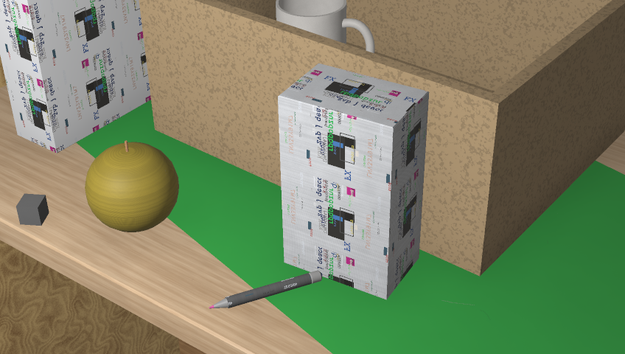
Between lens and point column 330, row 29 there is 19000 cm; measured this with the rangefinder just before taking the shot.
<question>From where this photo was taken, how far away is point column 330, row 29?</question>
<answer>19000 cm can't be right. It looks like about 104.9 cm.</answer>
